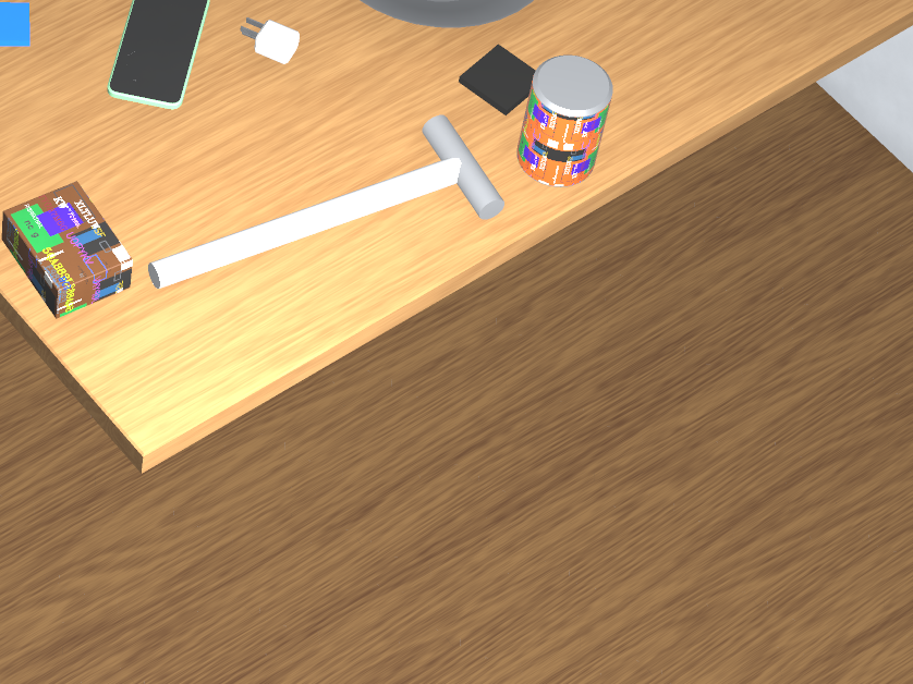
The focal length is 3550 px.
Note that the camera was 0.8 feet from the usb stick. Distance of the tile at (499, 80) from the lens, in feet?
11 feet
